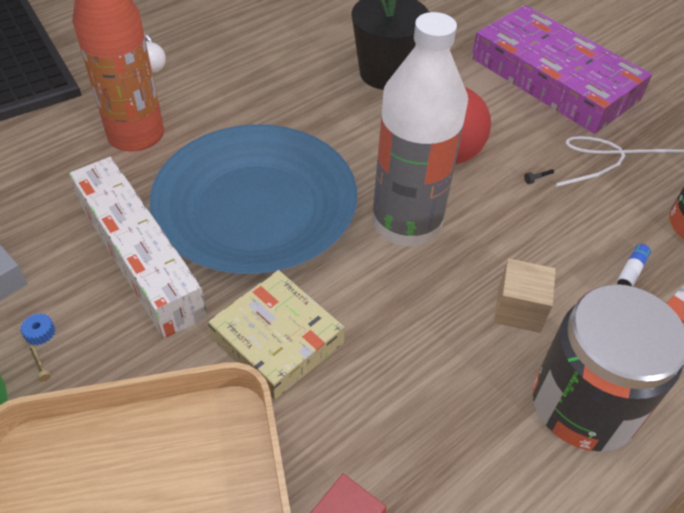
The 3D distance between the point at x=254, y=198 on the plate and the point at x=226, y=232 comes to 0.05 metres.
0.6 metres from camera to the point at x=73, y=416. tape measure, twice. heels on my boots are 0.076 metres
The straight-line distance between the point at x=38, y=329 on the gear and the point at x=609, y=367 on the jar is 0.48 metres.
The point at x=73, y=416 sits 0.6 metres from the camera.
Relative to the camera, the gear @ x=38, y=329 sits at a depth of 0.643 metres.
